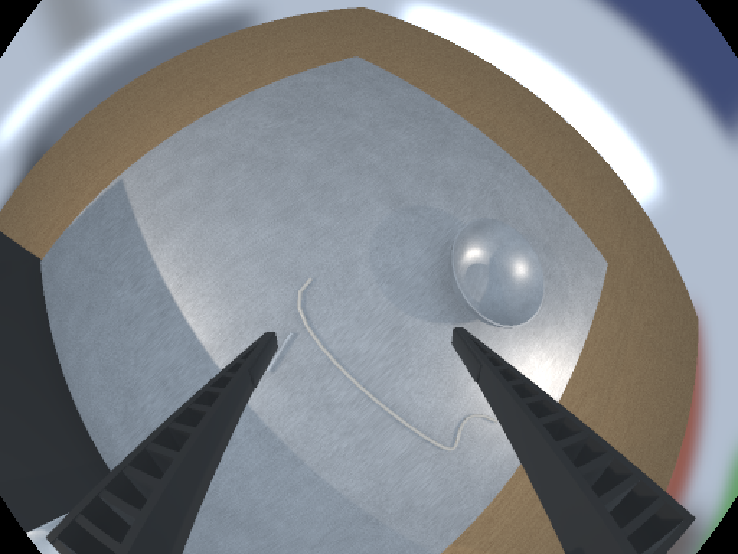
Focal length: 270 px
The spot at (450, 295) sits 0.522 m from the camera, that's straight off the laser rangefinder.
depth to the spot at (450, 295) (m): 0.522
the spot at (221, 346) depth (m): 0.418
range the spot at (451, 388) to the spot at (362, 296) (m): 0.245
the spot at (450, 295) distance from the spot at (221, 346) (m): 0.452
